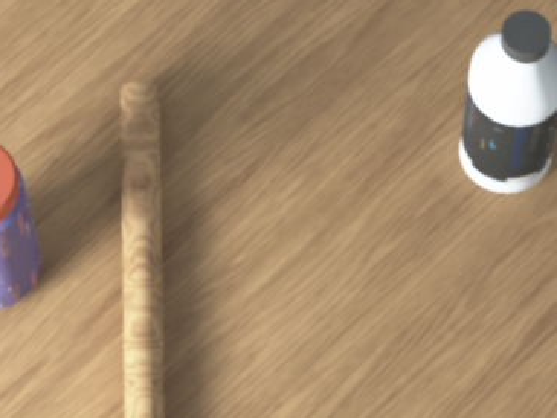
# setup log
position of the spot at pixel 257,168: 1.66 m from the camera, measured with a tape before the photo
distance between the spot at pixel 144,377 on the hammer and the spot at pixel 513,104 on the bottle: 0.28 m
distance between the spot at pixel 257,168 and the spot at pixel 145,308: 0.13 m
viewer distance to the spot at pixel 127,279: 1.6 m
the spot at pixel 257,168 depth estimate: 1.66 m
